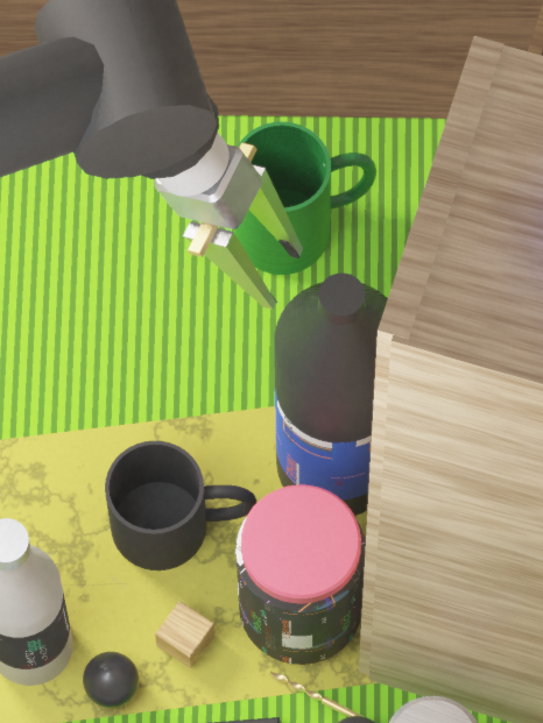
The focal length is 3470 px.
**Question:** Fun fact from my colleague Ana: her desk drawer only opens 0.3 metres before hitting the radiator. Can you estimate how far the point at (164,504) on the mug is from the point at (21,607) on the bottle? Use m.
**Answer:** ~0.22 m

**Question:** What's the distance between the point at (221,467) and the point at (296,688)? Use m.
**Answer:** ~0.18 m

